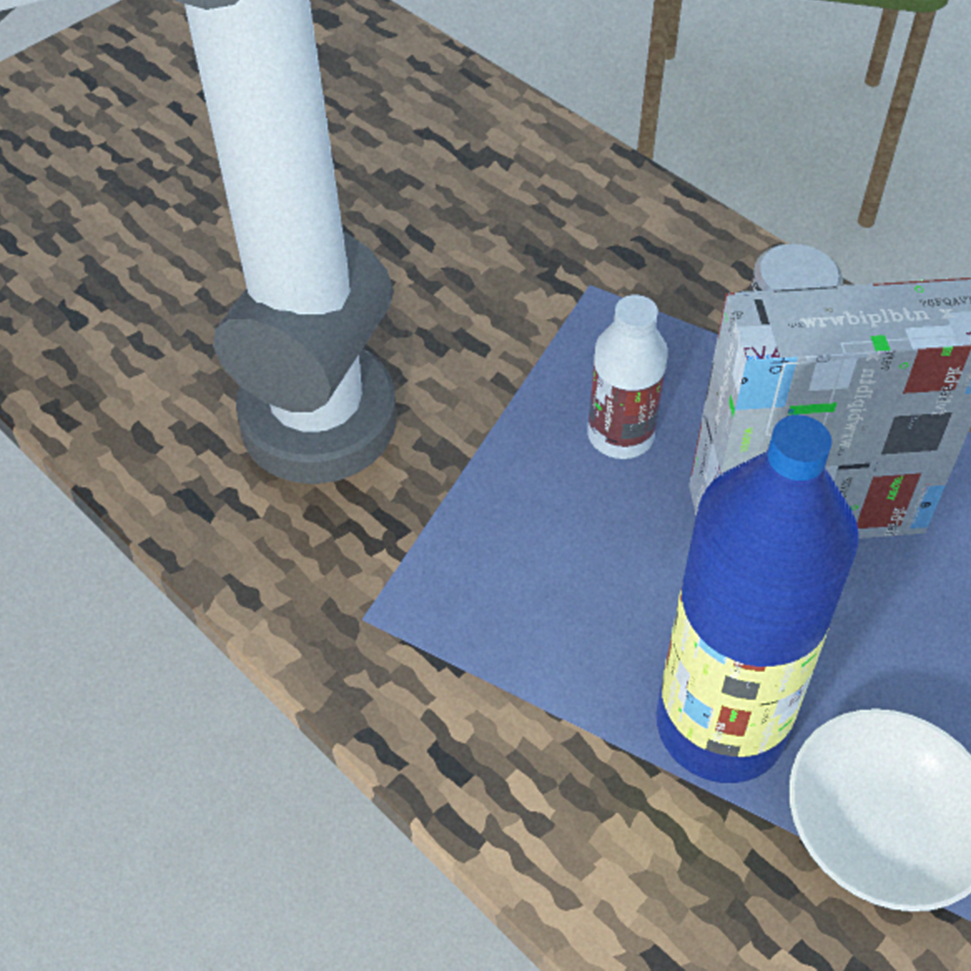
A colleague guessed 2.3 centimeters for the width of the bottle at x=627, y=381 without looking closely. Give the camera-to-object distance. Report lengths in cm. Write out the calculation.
Physical size ≈ 4.9 cm
Edge pixels: (594, 373), (662, 380)
Apparent size = √((662 − 594)² + (380 − 373)²) = 68 px
Focal length ≈ 1420 px
Distance = focal length × physical size ÷ apparent size = 1420 × 4.9 ÷ 68 = 102.3 cm
